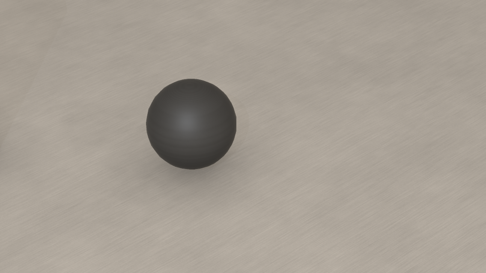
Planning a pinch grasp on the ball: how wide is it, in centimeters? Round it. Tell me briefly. The span of the ball from edge to edge is 6 centimeters.
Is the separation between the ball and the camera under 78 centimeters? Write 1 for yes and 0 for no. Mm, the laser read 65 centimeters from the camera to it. 1
